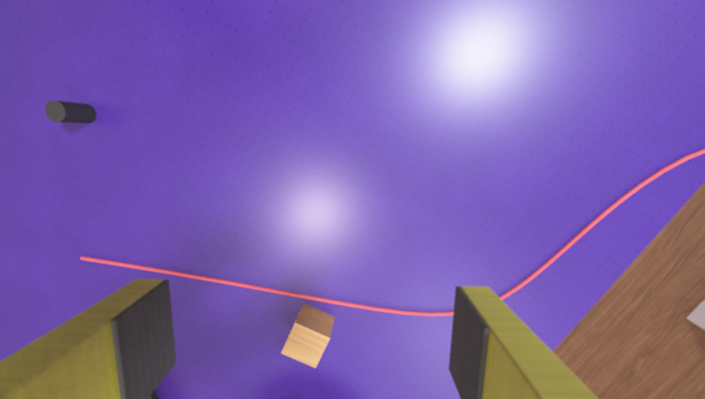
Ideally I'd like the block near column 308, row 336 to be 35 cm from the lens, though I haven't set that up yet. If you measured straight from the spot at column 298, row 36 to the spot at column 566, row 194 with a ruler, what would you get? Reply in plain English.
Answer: That's roughly 24.6 cm.
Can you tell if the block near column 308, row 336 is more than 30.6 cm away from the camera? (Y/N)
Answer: N
